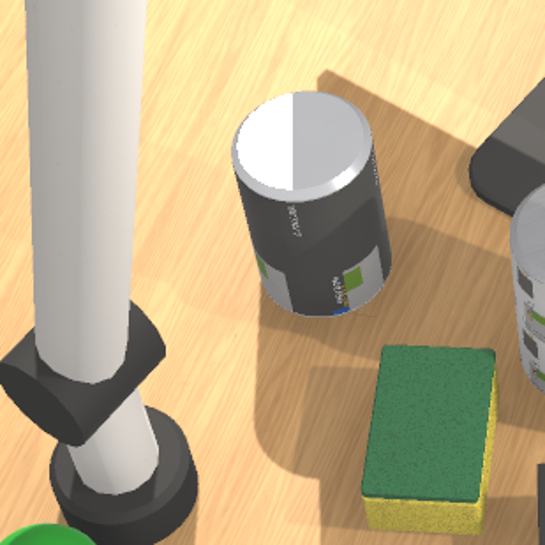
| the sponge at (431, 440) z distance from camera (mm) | 1147 |
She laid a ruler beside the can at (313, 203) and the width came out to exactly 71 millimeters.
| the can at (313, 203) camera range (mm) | 1155 |
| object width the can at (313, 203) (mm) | 71 |
